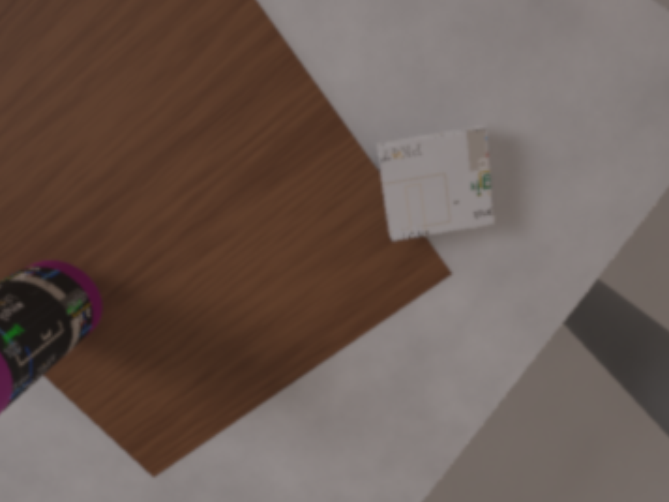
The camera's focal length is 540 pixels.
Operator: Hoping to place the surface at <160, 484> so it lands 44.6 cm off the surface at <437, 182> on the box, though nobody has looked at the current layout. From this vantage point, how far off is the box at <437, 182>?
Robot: Approximately 33 cm.
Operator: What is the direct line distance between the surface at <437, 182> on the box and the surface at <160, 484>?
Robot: Approximately 31.8 cm.
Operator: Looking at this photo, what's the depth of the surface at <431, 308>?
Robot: Approximately 37.8 cm.
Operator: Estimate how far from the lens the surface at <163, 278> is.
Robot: Approximately 37.6 cm.
